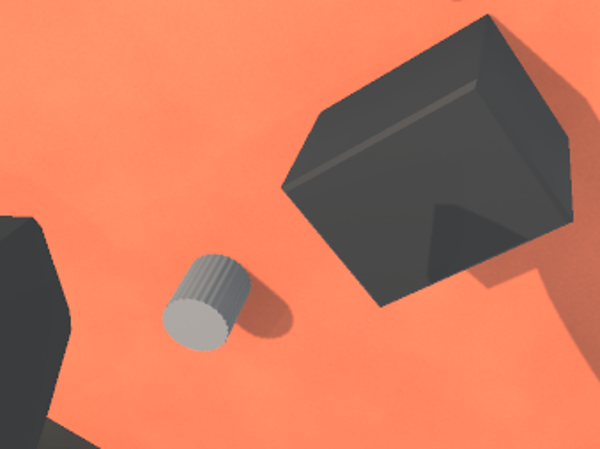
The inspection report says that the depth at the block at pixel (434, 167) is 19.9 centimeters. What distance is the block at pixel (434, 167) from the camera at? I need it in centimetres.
19.9

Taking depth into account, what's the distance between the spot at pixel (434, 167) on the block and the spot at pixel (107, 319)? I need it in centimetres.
17.7

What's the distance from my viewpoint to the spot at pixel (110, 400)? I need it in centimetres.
35.8

